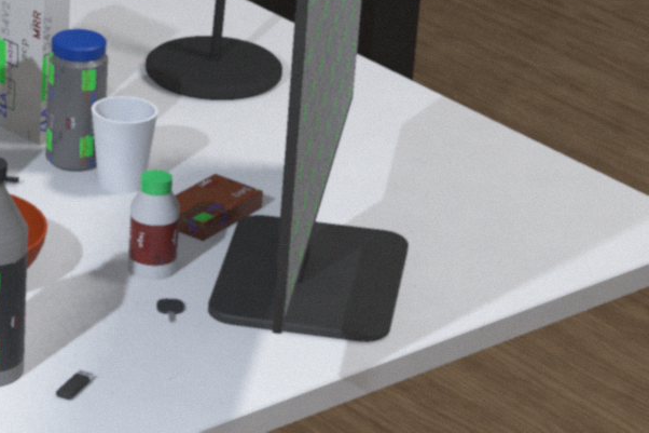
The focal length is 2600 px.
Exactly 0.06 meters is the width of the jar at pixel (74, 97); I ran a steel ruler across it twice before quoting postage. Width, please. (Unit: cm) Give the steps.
True span ≈ 6.0 cm (given)
So the width is 6.0 cm.
